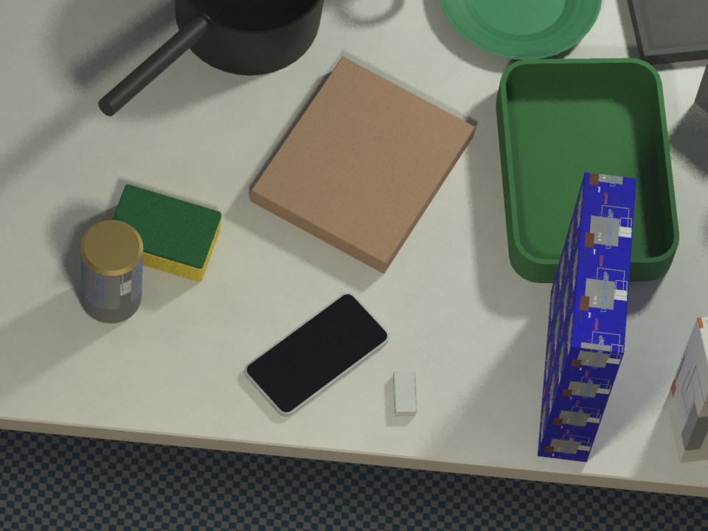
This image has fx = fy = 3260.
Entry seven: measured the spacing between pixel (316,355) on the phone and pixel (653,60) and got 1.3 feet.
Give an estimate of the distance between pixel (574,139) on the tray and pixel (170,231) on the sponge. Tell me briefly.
I get 1.1 feet.
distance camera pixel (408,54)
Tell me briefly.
The depth is 8.9 feet.
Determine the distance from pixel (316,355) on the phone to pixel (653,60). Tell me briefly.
I get 1.3 feet.
